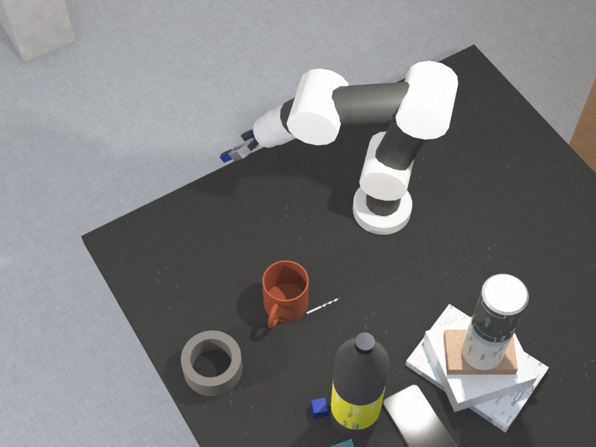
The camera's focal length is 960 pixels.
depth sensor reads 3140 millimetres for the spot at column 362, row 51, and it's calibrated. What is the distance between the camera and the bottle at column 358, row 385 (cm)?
152 cm.

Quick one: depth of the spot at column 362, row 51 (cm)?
Depth: 314 cm.

